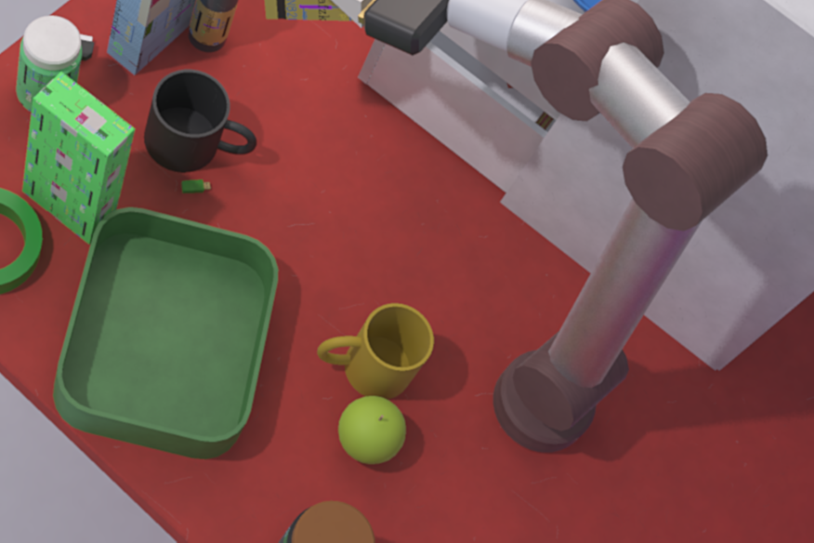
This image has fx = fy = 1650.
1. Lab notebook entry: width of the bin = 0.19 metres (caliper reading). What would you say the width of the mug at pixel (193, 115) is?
approximately 0.09 metres
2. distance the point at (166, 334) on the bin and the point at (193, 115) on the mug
approximately 0.25 metres
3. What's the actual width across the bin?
0.19 metres
